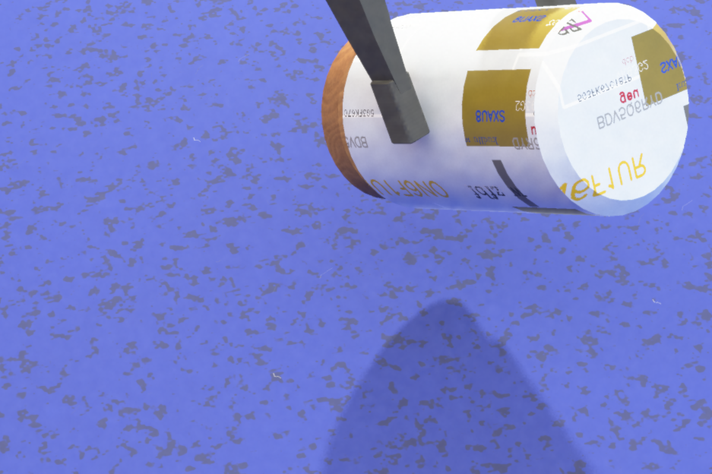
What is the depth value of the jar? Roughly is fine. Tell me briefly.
90 centimeters from the camera.
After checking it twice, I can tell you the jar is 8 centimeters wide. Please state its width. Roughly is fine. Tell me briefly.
8 centimeters wide.
